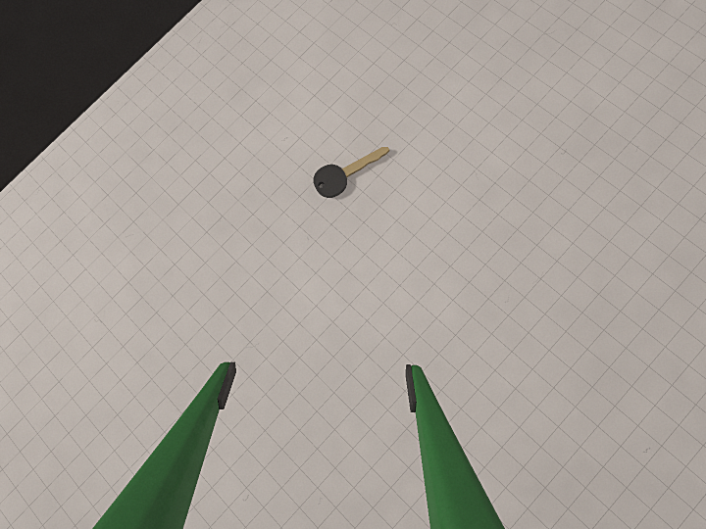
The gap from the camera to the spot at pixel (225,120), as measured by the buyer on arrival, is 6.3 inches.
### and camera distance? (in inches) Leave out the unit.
6.3

